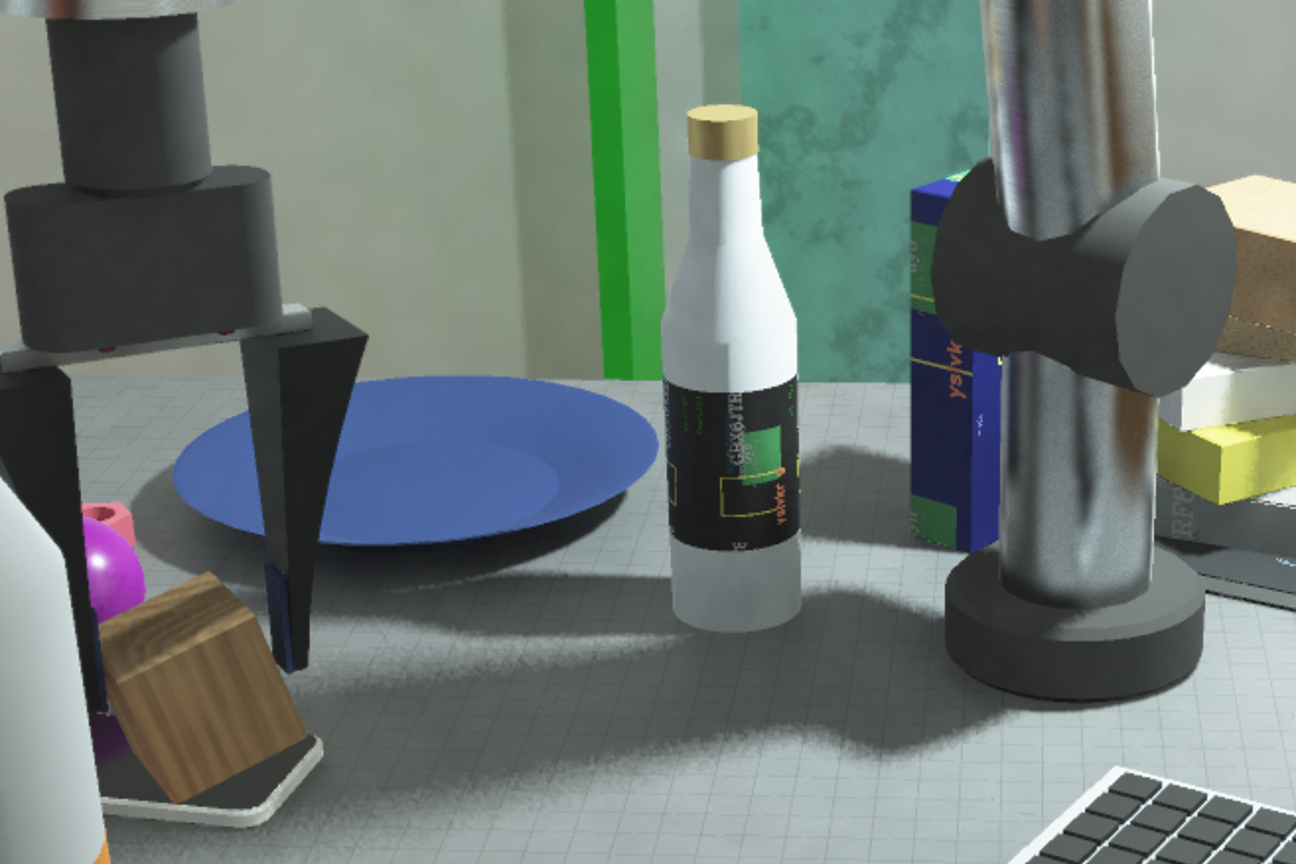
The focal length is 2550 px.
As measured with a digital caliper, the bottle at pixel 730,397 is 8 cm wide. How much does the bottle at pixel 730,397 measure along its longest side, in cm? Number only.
32

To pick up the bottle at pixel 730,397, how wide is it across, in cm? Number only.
8

